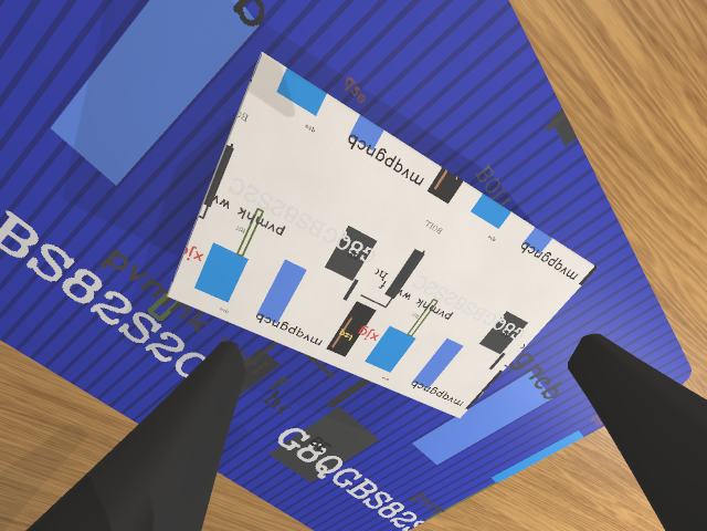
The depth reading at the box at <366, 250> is 14.3 cm.
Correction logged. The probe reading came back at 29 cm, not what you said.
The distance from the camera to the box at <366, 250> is 29 cm.
